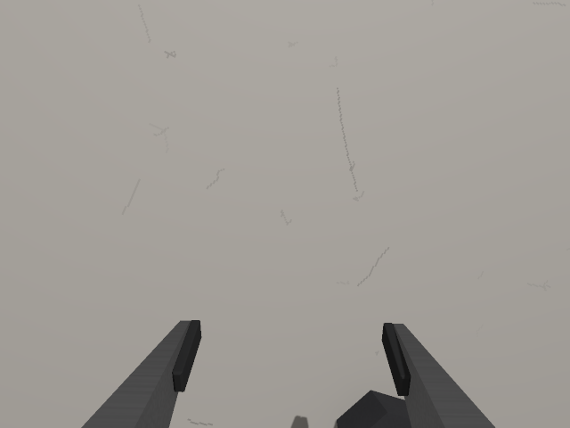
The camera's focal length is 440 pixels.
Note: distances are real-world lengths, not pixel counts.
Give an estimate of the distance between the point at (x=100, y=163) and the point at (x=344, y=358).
about 3.7 inches
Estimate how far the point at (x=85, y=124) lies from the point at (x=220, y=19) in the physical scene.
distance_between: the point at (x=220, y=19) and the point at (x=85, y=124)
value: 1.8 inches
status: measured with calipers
1.8 inches
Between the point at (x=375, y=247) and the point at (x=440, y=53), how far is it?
about 2.4 inches
